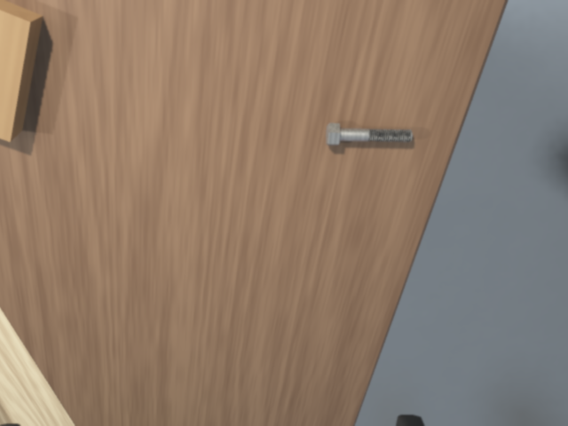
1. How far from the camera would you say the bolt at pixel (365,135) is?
Approx. 18.9 centimetres.
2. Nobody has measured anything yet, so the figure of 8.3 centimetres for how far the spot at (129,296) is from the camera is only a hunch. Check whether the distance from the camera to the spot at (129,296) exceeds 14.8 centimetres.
Yes.
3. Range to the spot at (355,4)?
Approx. 17.1 centimetres.
